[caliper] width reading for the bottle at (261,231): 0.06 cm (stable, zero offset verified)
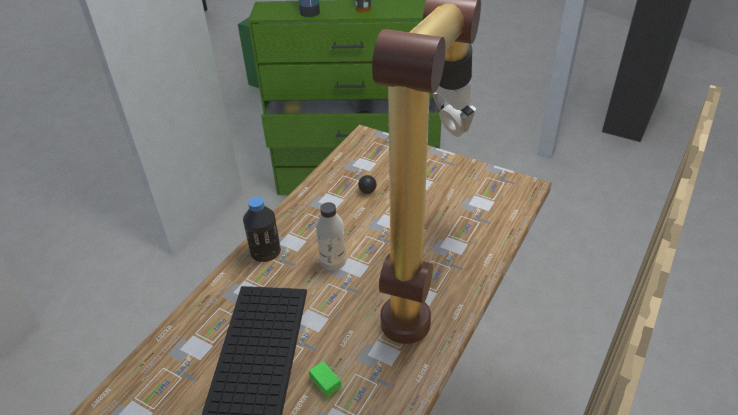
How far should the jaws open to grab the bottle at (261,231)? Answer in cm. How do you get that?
0.06 cm can't be right, so I'll go by the picture.
Distance from the camera ≈ 123.6 cm
Edges: (245, 232), (276, 226)
Size in the image = √((276 - 245)² + (232 - 226)²) = 32 px
Focal length ≈ 620 px
Actual size = distance from the camera · size in the image / focal length = 123.6 · 32 / 620 = 6.4 cm
